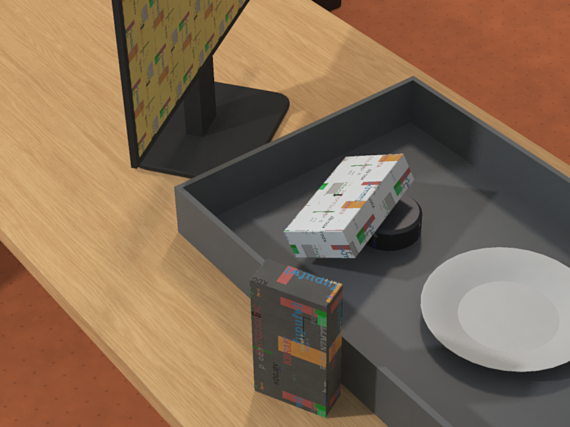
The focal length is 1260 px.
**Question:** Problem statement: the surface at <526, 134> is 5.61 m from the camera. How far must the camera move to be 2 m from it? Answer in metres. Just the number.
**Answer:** 3.61

